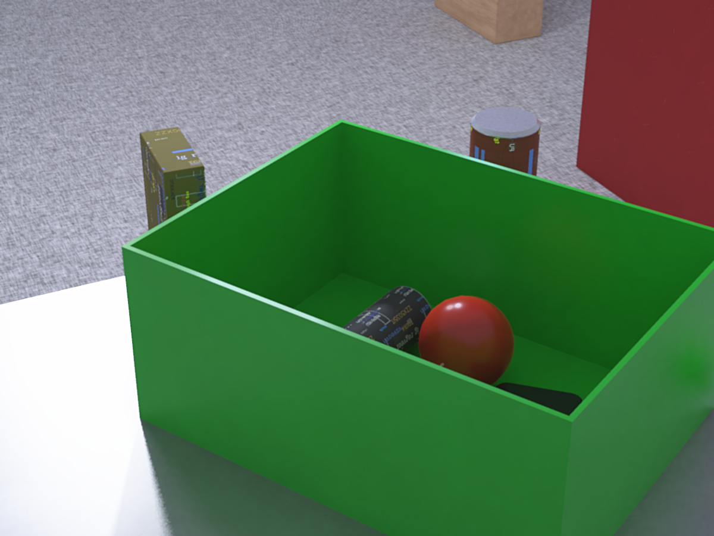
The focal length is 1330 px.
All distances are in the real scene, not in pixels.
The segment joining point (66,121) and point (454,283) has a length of 2718 millimetres.
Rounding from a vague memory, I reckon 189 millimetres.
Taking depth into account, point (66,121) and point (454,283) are 2718 millimetres apart.
